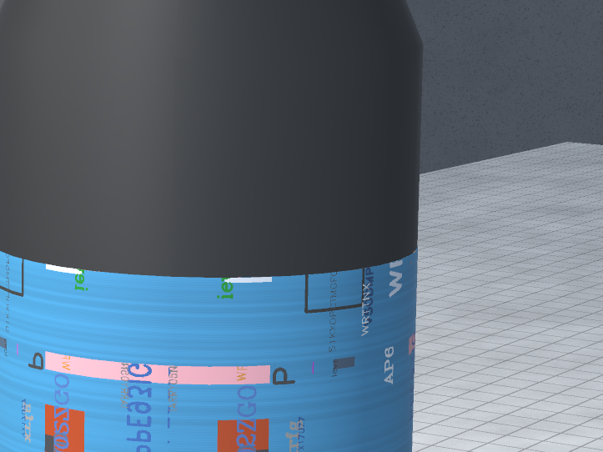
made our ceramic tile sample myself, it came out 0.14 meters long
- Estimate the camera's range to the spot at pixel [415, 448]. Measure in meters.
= 0.936
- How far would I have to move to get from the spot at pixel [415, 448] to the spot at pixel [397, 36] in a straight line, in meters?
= 0.514
